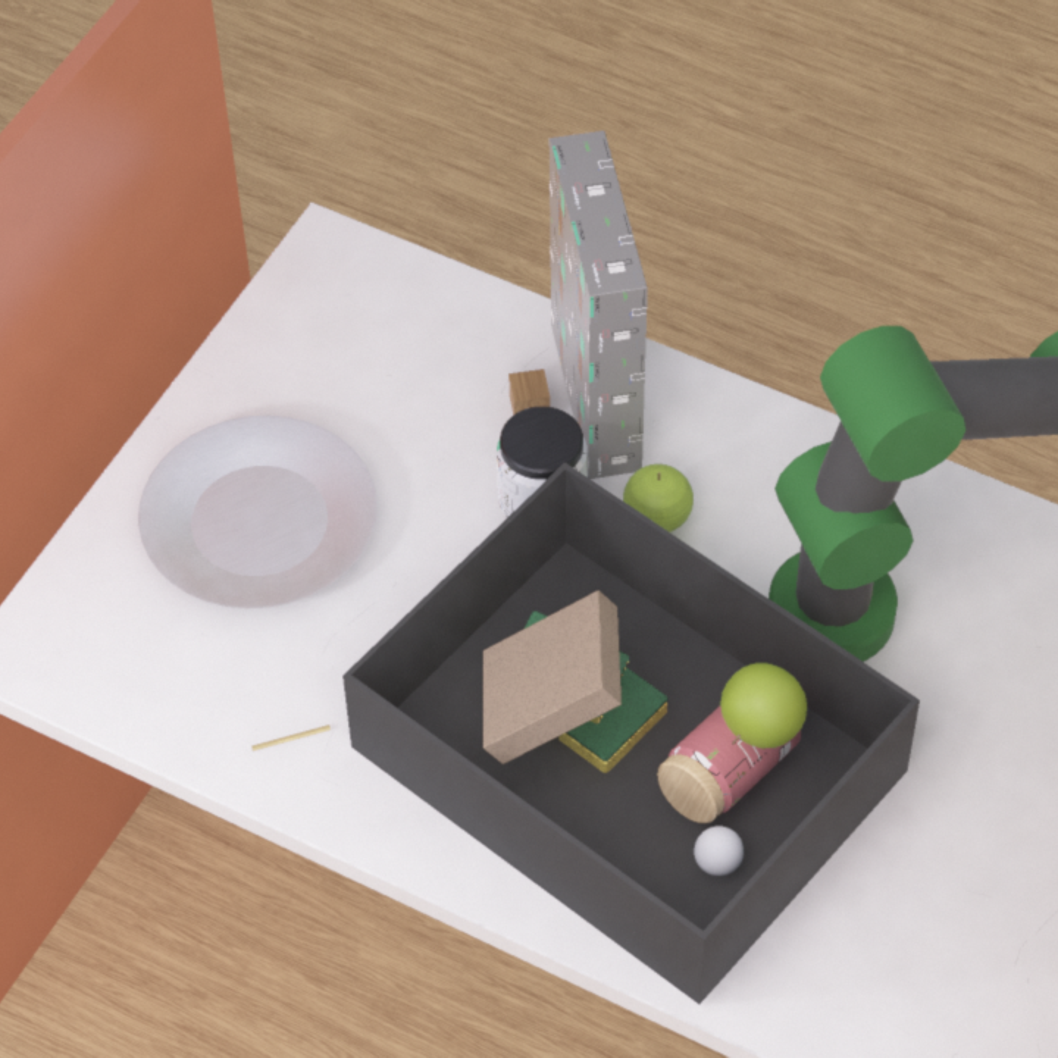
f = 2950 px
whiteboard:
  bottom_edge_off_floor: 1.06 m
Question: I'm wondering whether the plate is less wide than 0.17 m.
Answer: no

